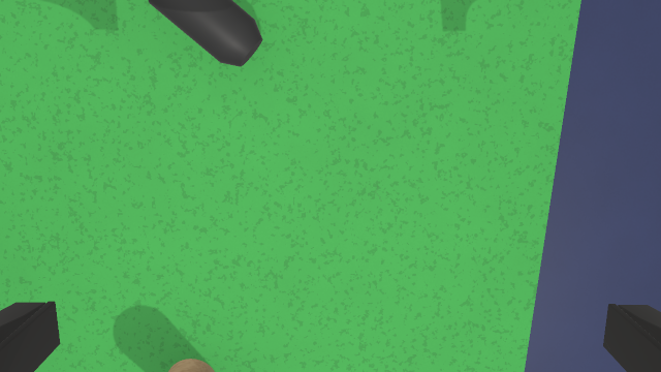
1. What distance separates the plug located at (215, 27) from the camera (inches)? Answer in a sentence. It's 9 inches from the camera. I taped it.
The camera is separated from the plug located at (215, 27) by 9 inches.
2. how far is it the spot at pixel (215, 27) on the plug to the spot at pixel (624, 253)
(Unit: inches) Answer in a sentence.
A straight line from the spot at pixel (215, 27) on the plug to the spot at pixel (624, 253) would be 8.6 inches long.
